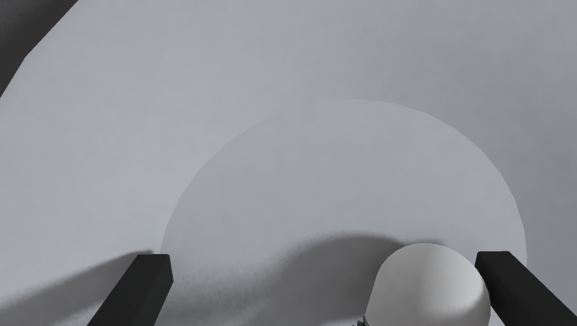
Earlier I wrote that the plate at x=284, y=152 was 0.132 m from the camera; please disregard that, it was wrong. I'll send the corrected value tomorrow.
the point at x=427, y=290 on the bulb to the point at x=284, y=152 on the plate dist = 0.055 m.
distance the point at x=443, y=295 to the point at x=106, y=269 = 0.097 m.
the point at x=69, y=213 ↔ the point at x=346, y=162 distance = 0.082 m.
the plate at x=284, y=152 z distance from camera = 0.111 m.
